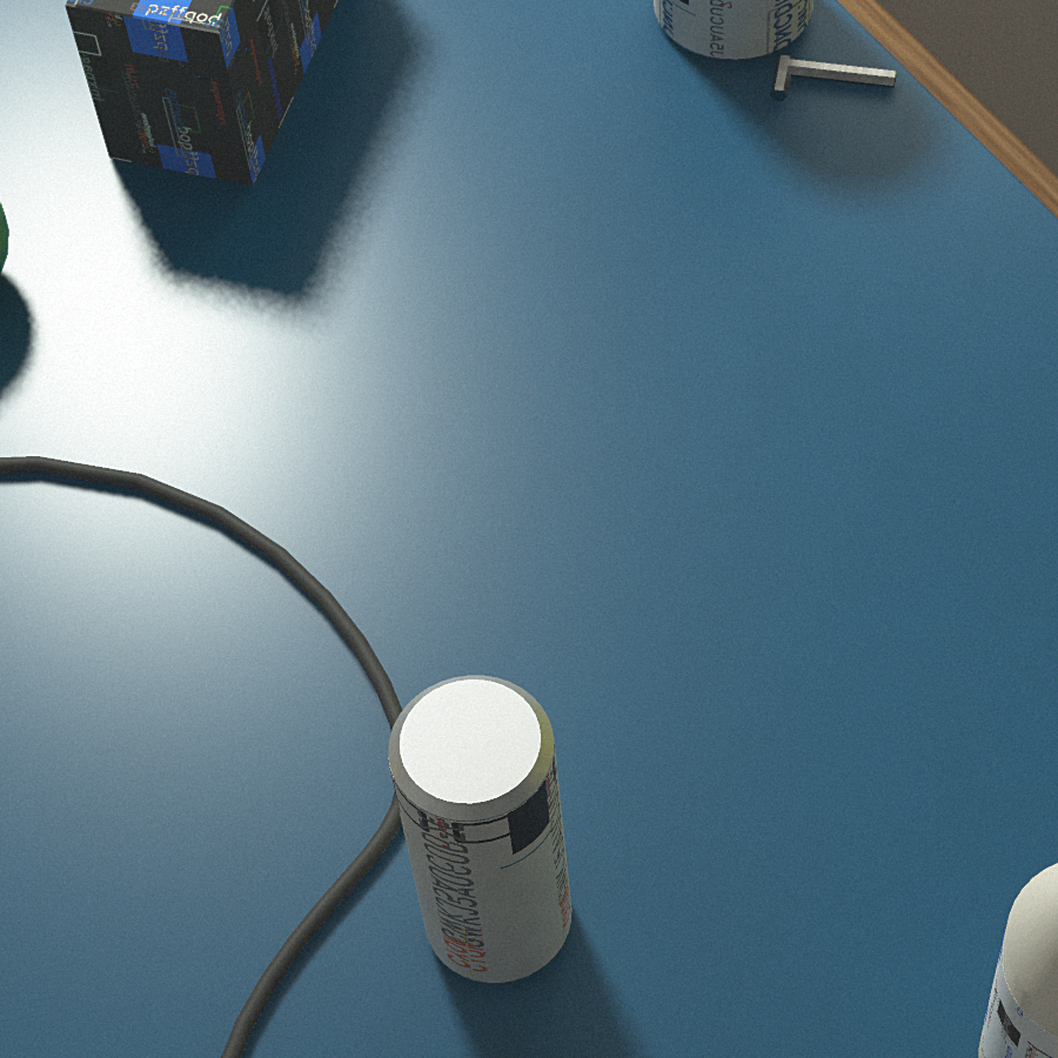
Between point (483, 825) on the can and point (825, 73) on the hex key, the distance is 47.4 cm.
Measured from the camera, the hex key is 114.2 cm away.
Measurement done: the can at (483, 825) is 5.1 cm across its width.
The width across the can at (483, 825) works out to 5.1 cm.
